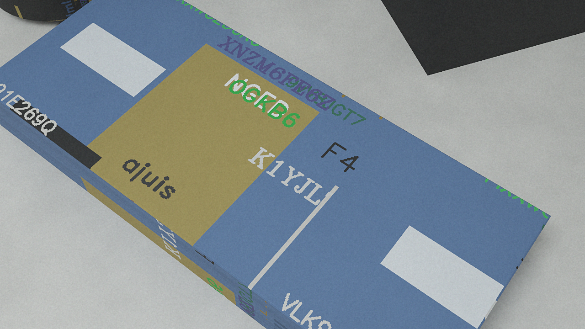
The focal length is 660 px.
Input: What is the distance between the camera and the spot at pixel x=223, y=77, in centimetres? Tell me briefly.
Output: Roughly 32.2 cm.
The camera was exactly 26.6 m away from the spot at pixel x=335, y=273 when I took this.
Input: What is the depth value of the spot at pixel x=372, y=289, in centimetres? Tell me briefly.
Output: Maybe 26.2 cm.
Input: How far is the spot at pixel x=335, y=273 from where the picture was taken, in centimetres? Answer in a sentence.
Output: That 26.6 m doesn't fit this picture. I'd estimate 26.6 cm.
